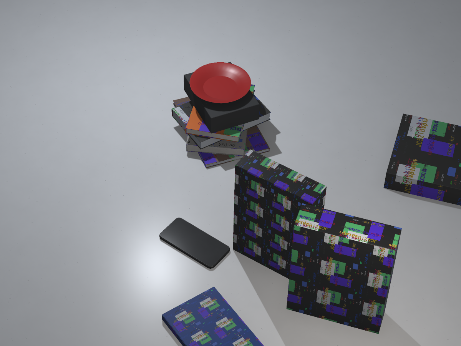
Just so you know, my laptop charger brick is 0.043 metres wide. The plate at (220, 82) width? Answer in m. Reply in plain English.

Approximately 0.14 metres.

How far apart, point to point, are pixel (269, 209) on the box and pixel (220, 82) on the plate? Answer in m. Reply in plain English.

Roughly 0.46 metres.

